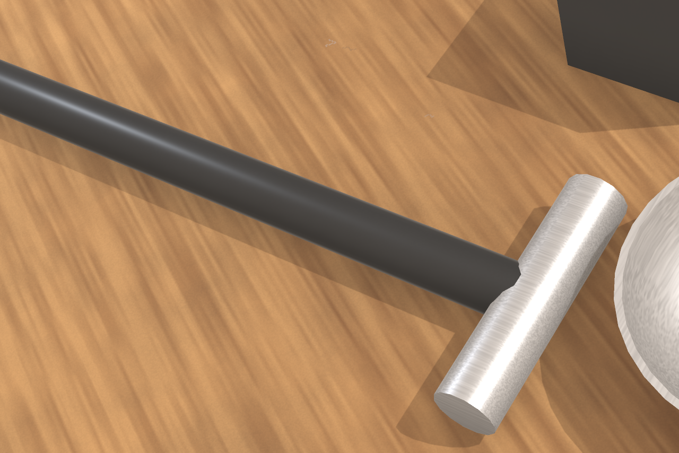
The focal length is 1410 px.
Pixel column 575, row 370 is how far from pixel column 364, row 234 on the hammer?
10.2 centimetres
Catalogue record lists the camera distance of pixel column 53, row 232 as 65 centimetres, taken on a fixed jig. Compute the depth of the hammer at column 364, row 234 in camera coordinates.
57.7 centimetres
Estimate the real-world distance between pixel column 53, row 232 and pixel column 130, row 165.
4.8 centimetres
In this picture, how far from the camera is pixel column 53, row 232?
65 centimetres
